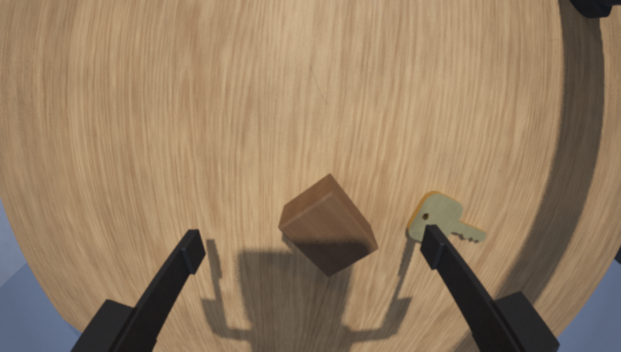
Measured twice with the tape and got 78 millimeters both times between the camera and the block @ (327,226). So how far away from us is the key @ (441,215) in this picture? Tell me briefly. The depth is 93 millimeters.
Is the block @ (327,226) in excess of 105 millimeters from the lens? No.
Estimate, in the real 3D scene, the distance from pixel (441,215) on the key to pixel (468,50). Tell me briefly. I get 71 millimeters.
